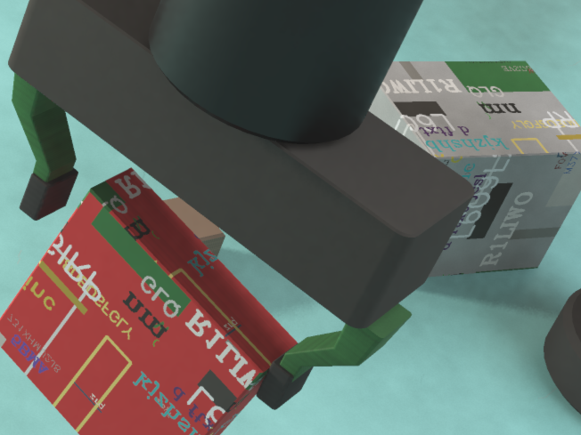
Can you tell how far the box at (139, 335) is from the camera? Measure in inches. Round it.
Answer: 23 in.
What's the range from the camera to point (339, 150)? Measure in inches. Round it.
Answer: 21 in.
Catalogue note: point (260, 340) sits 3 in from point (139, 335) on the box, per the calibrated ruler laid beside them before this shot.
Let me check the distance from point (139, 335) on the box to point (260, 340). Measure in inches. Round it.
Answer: 3 in.
